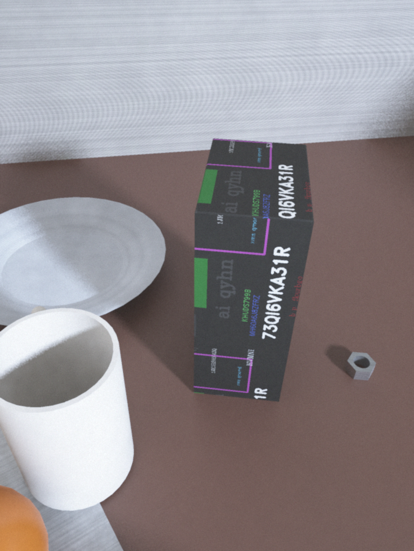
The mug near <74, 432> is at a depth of 245 millimeters.
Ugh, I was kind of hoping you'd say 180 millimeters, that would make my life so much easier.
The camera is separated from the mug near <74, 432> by 245 millimeters.
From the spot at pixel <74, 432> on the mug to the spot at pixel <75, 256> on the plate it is 264 millimeters.
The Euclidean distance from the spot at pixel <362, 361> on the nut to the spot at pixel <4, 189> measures 453 millimeters.
